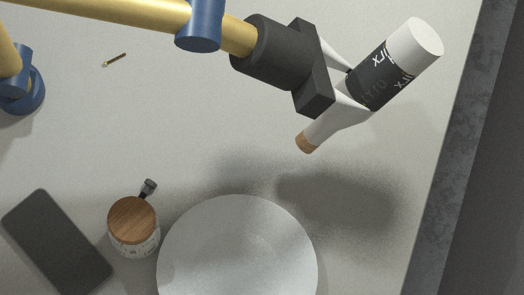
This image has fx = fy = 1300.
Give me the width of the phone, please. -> Probably around 0.08 metres.
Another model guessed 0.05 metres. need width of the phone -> 0.08 metres
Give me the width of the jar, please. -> I'd estimate 0.06 metres.
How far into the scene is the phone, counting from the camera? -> Around 1.73 metres.
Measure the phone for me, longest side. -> It's about 0.16 metres long.
